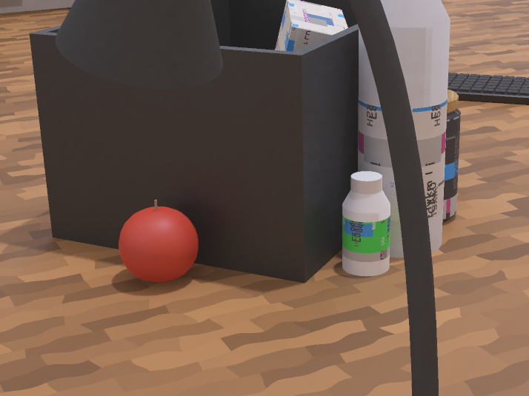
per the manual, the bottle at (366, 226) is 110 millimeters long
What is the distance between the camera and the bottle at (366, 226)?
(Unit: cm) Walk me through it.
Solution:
Actual size ~ 11.0 cm (your figure)
Edges: (366, 171), (366, 275)
Size in pixels = 275 - 171 = 104 px
Focal length ~ 1000 px
Depth = focal length * actual size / size in pixels = 1000 * 11.0 / 104 = 105.8 cm
